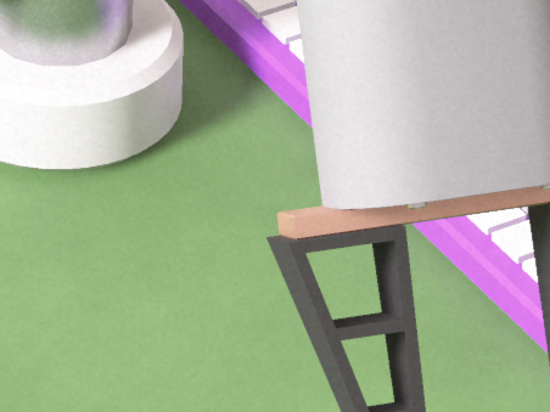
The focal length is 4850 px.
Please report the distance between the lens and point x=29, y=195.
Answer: ~1698 mm
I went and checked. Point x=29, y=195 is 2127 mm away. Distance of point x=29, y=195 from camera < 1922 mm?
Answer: No
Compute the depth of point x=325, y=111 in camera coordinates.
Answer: ~1483 mm
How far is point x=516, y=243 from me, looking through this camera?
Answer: ~2072 mm
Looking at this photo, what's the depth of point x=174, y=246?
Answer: ~2099 mm
